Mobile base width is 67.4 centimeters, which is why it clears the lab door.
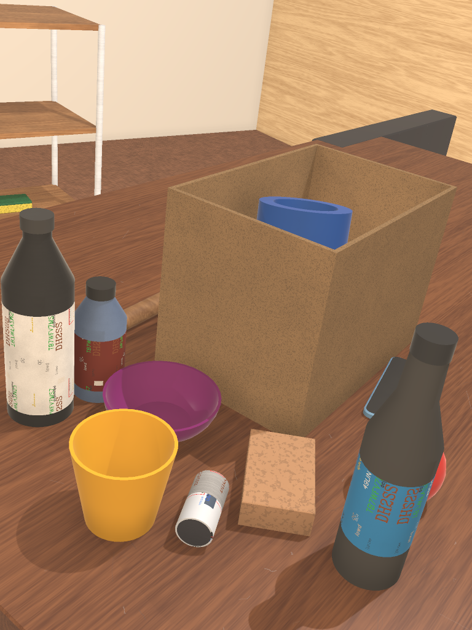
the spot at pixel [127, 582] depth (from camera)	54.7 centimeters
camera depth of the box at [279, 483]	62.5 centimeters
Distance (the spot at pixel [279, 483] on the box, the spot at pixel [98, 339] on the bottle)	23.2 centimeters
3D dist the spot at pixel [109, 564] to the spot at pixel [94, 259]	56.6 centimeters
